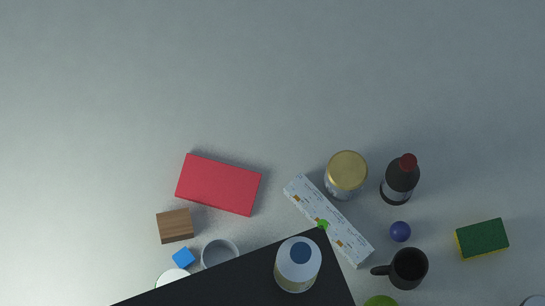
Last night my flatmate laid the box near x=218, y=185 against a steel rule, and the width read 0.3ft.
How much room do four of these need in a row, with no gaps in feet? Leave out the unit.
1.2
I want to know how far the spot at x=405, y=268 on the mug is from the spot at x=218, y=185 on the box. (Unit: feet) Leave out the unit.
1.4
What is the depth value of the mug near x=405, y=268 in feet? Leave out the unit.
13.9
